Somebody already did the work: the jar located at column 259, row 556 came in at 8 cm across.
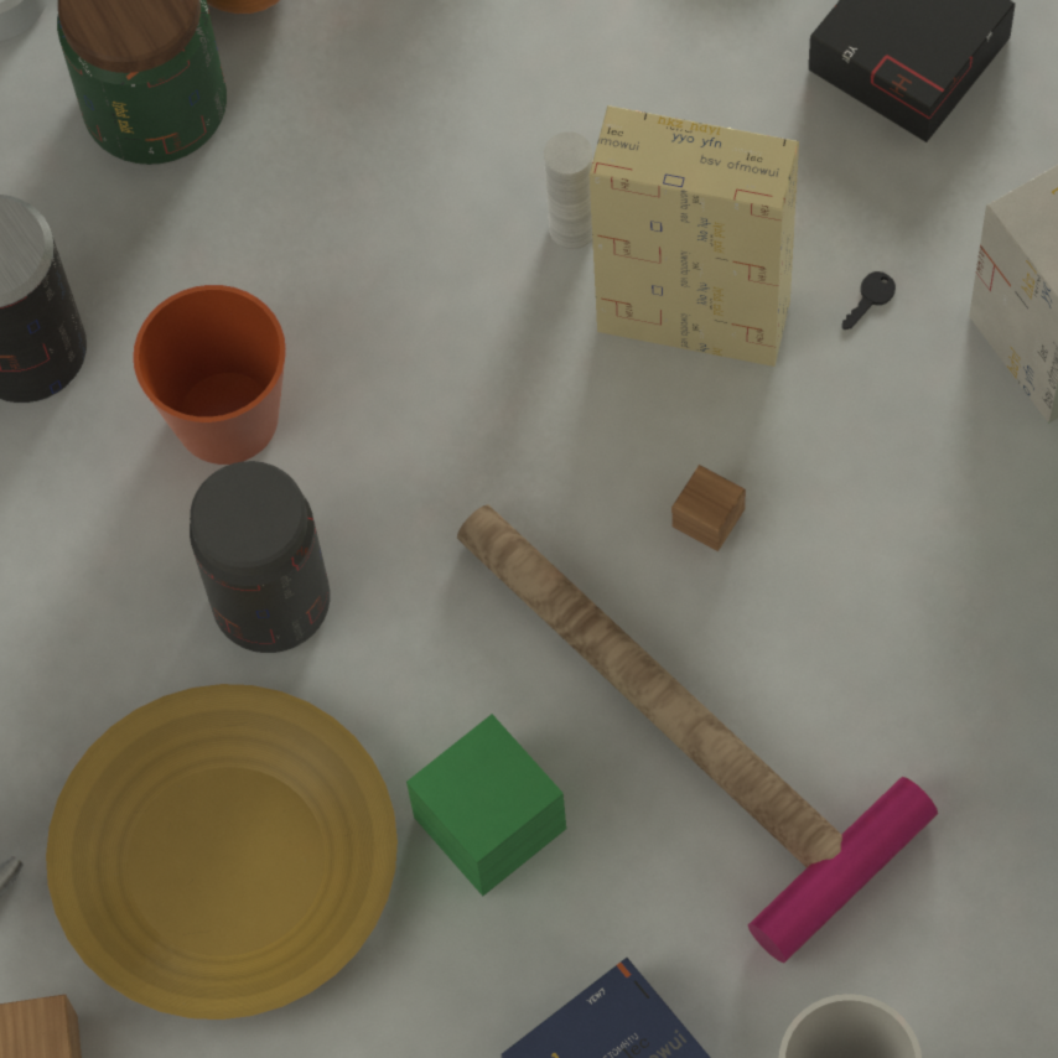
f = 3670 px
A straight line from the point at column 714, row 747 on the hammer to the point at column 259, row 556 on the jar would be 33 cm long.
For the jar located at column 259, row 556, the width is 8 cm.
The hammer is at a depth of 246 cm.
